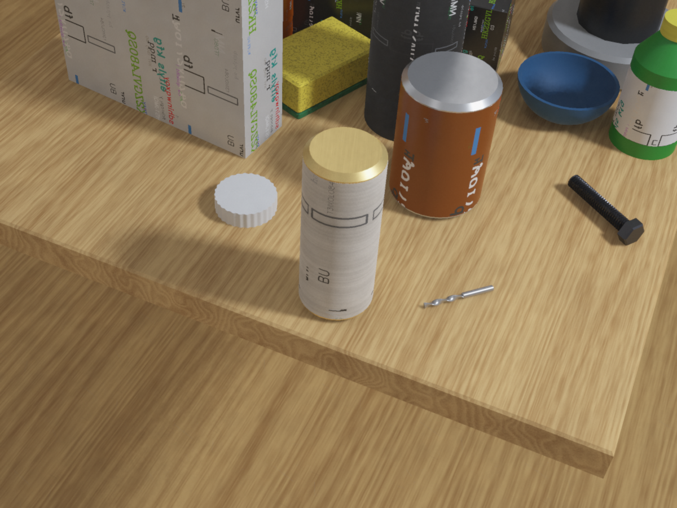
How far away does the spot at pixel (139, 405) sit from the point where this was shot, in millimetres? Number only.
1552

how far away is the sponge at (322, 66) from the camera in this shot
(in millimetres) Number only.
814

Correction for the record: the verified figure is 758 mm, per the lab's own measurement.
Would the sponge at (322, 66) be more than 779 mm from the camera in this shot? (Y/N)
N.

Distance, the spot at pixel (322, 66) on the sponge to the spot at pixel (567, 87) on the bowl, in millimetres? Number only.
212

